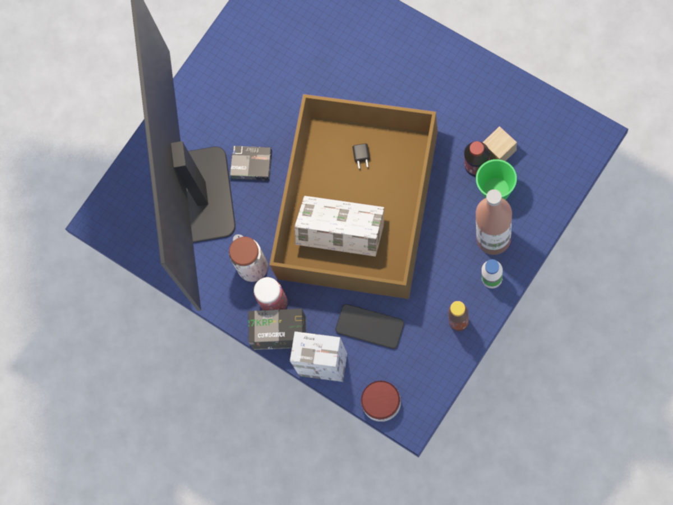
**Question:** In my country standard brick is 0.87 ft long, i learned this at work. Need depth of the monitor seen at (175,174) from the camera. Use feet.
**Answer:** 10.4 ft.

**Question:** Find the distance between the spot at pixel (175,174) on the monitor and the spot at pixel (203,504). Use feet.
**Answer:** Looks like 3.5 ft.

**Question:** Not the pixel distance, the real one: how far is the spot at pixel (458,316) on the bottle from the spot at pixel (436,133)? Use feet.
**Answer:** About 1.5 ft, straight-line.

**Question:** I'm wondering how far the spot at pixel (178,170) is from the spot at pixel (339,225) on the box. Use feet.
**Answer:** Estimated: 1.2 ft.

